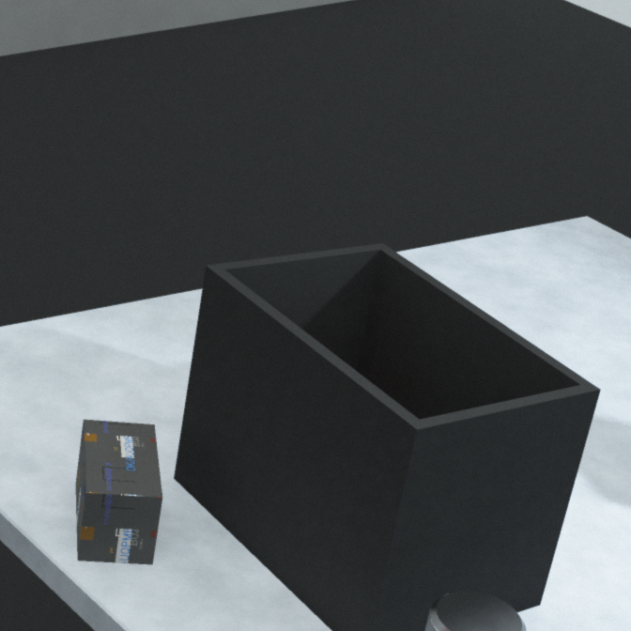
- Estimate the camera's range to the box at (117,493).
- Approximately 1357 mm.
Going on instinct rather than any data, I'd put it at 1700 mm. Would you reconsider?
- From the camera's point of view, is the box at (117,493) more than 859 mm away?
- Yes.
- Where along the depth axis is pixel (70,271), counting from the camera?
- Approximately 3563 mm.
